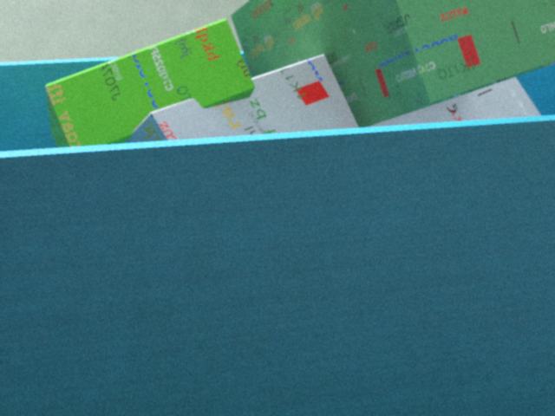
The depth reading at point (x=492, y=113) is 58.5 centimeters.
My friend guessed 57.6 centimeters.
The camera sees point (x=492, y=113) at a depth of 58.5 centimeters.
